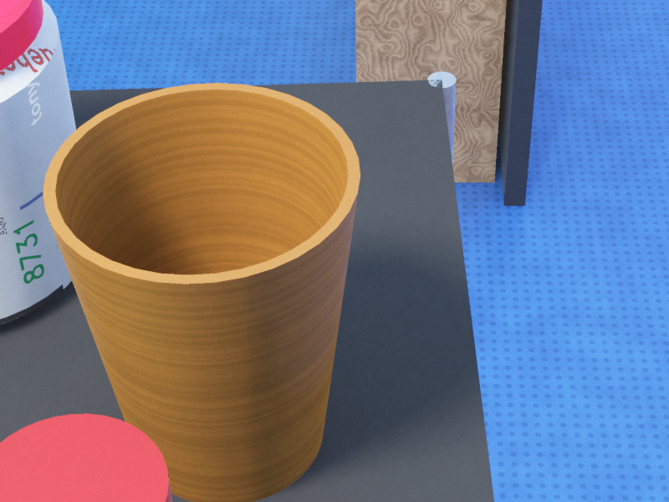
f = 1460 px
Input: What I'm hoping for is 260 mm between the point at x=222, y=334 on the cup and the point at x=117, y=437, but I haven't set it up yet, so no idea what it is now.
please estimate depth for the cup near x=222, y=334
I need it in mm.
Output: 347 mm
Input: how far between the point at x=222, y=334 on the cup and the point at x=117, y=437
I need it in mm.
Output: 123 mm
